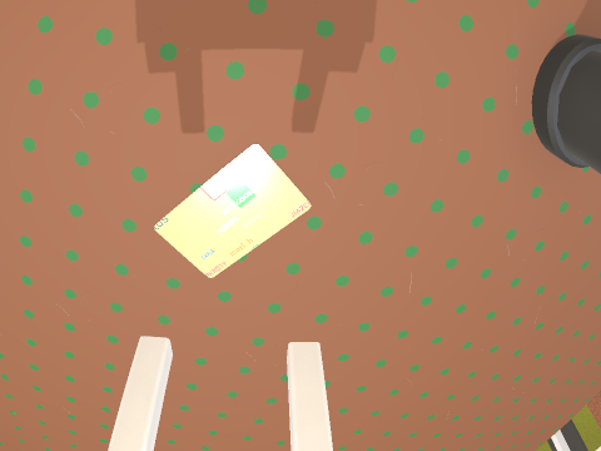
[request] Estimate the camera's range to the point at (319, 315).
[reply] It's about 29.6 cm away.
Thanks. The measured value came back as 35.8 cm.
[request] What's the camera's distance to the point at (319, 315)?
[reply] It's 35.8 cm away.
